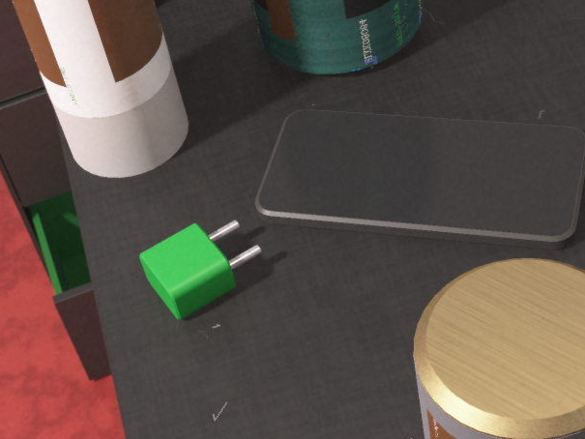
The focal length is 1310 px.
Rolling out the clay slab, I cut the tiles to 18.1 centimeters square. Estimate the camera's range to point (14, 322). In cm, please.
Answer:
164.7 centimeters
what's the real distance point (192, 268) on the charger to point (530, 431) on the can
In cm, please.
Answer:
22.4 centimeters
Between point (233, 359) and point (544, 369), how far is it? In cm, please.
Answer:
19.8 centimeters
